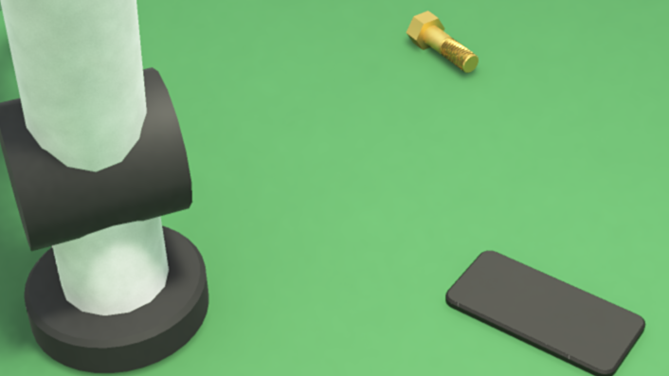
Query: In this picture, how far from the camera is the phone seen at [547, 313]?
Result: ~36.6 inches
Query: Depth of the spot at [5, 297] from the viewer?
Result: ~38.2 inches
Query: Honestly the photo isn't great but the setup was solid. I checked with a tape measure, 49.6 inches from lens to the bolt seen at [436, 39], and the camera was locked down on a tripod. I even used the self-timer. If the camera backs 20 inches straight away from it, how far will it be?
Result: 69.6 inches
